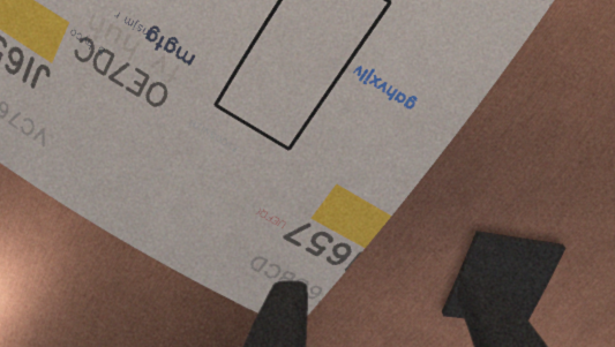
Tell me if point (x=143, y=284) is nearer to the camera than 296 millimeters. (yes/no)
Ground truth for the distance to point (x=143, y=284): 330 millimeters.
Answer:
no
